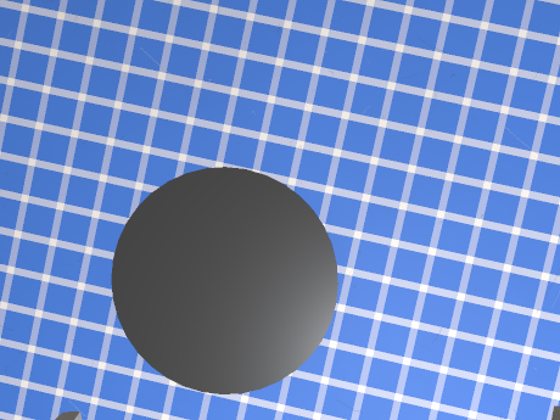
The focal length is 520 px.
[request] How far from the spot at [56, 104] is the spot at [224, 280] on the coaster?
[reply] about 10.8 cm
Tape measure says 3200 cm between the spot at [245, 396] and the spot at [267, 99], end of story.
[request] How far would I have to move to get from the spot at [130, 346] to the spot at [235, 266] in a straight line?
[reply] about 6.1 cm
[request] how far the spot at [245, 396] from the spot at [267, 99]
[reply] It looks closer to 13.2 cm, so I'd double-check that 3200 cm.
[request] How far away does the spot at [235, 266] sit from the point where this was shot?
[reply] about 22.6 cm
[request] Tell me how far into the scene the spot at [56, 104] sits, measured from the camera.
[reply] about 23.5 cm
